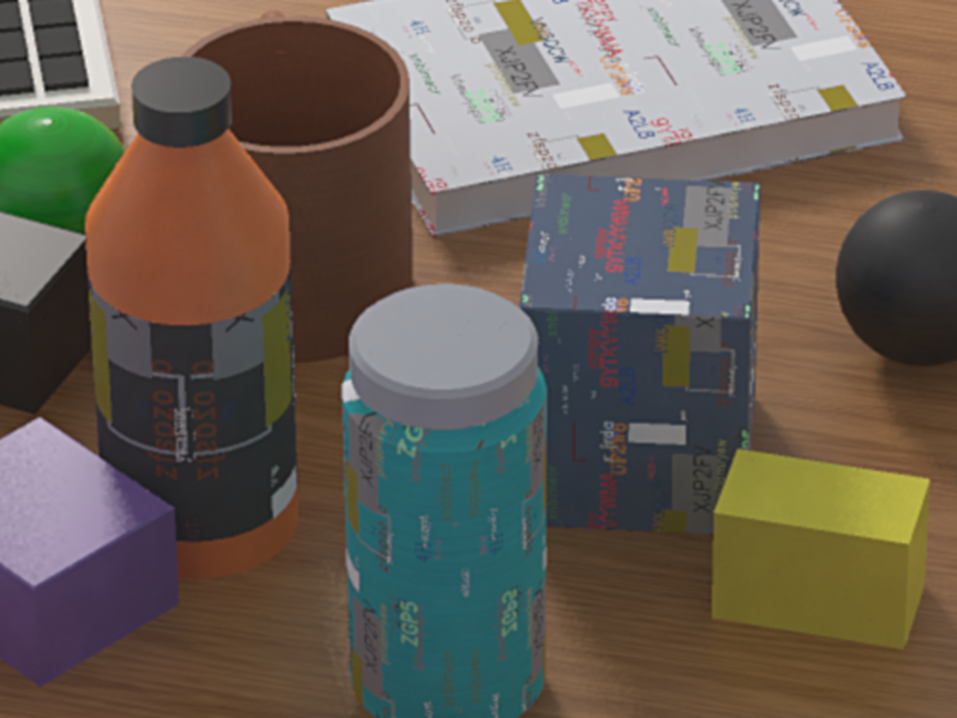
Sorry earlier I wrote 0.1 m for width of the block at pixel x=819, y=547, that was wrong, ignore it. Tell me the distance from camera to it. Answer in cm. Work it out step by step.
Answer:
Physical span ≈ 6.6 cm
Endpoints: (715, 532), (925, 565)
Span in the image = √((925 − 715)² + (565 − 532)²) = 213 px
Focal length ≈ 5600 px
Distance from the camera = focal length × physical span ÷ span in the image = 5600 × 6.6 ÷ 213 = 173.5 cm
